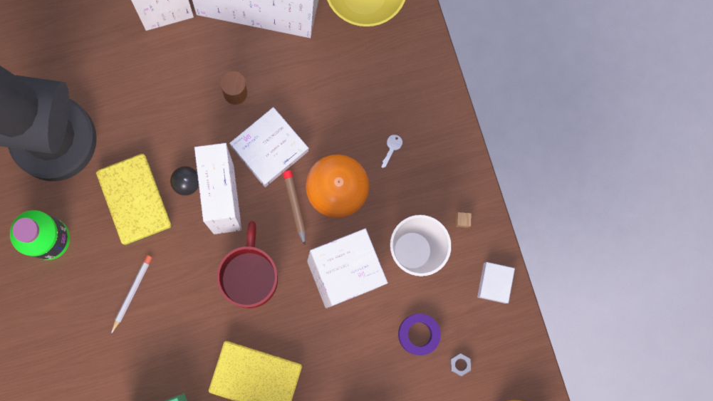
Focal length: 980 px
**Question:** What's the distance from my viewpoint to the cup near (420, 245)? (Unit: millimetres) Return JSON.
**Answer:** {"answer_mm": 1339}

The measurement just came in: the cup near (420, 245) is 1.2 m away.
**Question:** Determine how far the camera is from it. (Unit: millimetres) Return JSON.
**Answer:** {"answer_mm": 1200}

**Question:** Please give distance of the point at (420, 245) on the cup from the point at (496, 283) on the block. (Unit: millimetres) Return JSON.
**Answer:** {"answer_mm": 100}

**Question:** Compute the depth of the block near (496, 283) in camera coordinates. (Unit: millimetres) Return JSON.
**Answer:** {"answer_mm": 1185}

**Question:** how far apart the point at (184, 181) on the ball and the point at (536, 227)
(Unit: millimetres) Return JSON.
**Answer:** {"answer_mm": 835}

